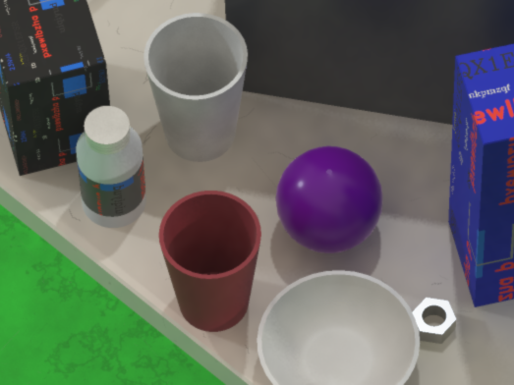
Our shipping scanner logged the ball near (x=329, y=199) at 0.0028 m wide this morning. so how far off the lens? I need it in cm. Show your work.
0.0028 m can't be right, so I'll go by the picture.
True span ≈ 7.1 cm
Edges: (276, 199), (382, 199)
Span in the image = 382 - 276 = 106 px
Focal length ≈ 3890 px
Depth = focal length * true span / span in the image = 3890 * 7.1 / 106 = 260.6 cm
